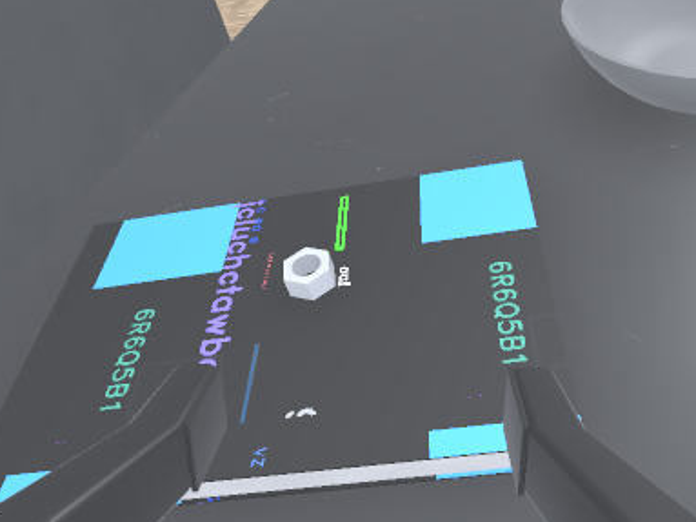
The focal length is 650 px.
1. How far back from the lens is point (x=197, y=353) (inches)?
Somewhere near 10.4 in.
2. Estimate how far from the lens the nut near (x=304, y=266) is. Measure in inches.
The camera is 11 in from the nut near (x=304, y=266).
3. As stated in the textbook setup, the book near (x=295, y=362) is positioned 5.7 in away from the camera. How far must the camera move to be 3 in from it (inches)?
Going by the figure you gave, it's 2.7 in.
